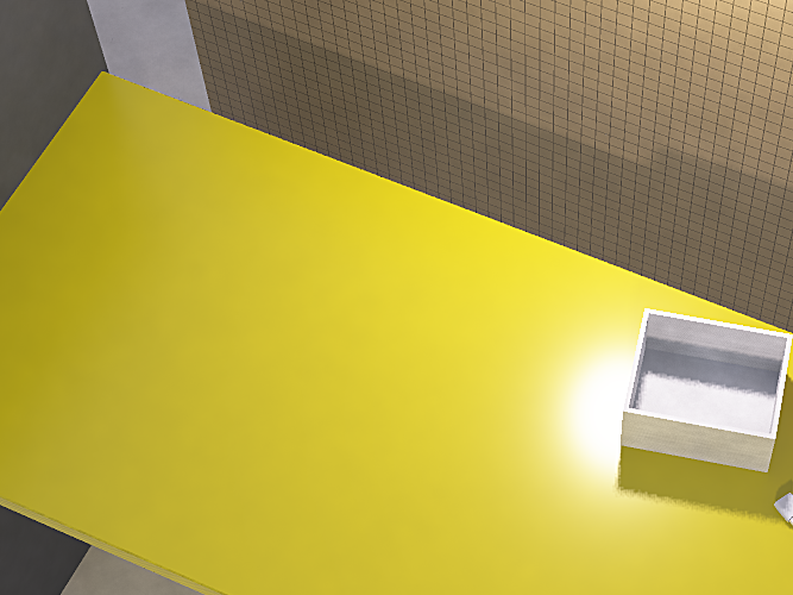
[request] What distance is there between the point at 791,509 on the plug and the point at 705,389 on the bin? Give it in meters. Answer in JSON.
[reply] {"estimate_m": 0.19}
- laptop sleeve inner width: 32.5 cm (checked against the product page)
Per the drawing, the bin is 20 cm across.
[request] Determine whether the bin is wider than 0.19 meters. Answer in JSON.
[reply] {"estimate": true}
